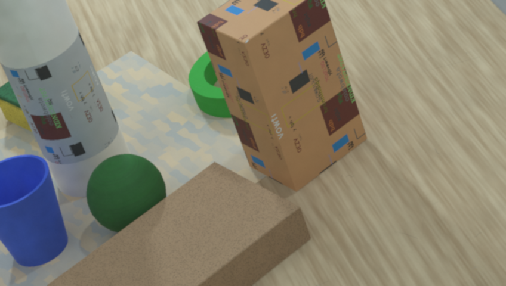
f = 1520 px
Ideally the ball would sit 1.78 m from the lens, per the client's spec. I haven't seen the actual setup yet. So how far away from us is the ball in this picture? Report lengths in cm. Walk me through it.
Physical span ~ 6.8 cm
Opposite edges: (91, 211), (153, 165)
Span in pixels = sqrt((153 - 91)**2 + (211 - 165)**2) = 77 px
Depth = focal length * physical span / span in pixels = 1520 * 6.8 / 77 = 134.2 cm
